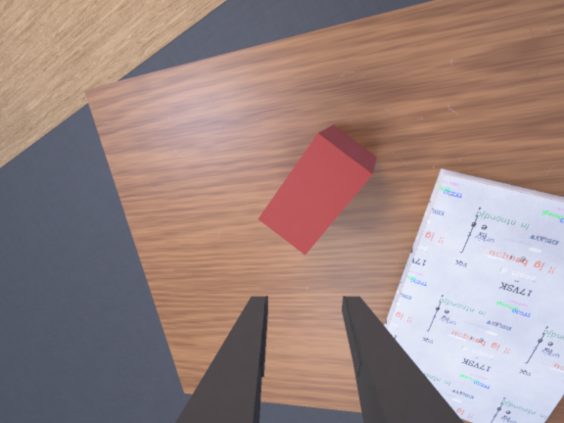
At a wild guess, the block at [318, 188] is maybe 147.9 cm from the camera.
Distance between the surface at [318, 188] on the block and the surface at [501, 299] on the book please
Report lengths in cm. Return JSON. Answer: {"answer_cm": 17.7}
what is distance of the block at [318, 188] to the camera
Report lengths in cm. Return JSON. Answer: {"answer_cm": 23.4}
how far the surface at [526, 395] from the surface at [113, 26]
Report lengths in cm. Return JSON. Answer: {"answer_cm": 131.5}
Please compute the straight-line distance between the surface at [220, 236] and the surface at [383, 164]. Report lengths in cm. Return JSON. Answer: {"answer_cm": 17.8}
